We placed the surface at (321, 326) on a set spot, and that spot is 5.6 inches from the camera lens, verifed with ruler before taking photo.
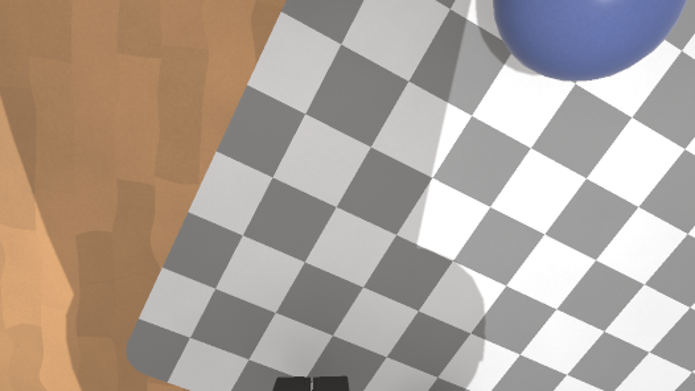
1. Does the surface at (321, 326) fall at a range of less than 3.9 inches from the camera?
No
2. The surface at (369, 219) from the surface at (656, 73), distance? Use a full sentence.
A string stretched from the surface at (369, 219) to the surface at (656, 73) would measure 3 inches.
